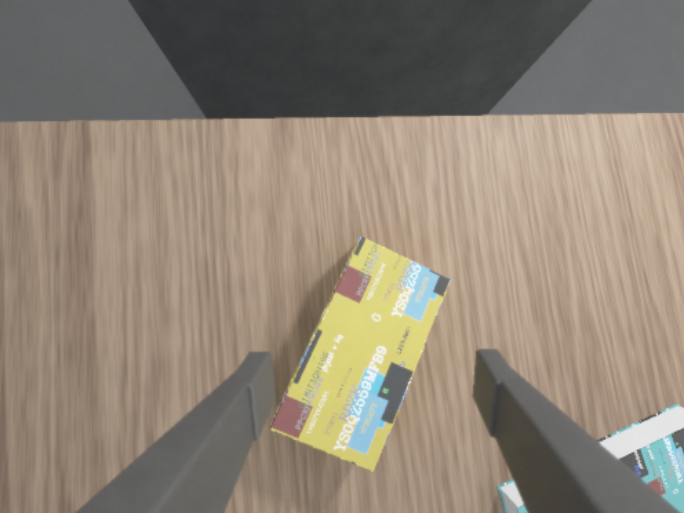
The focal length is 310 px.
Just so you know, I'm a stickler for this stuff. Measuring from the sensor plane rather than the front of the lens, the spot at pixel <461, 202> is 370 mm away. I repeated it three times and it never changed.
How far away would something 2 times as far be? 740 mm
